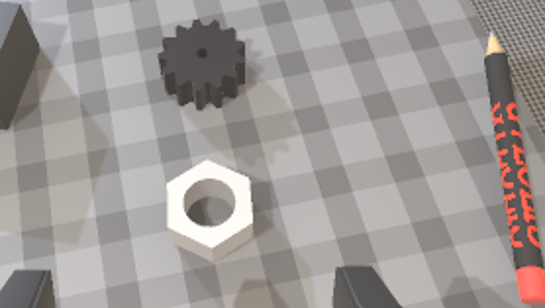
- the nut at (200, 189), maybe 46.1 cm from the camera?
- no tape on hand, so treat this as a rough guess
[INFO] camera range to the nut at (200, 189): 28 cm
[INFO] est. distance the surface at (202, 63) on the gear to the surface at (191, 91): 1.5 cm
